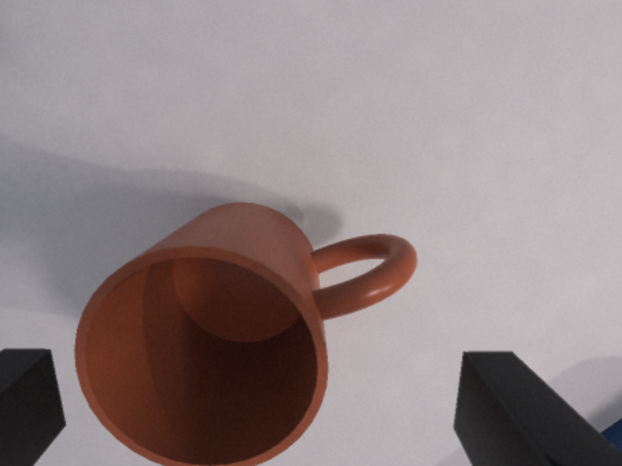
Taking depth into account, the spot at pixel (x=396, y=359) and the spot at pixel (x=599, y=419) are 0.114 meters apart.
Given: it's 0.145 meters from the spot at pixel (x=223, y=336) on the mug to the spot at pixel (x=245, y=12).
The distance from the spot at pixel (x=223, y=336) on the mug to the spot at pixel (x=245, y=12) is 0.145 meters.
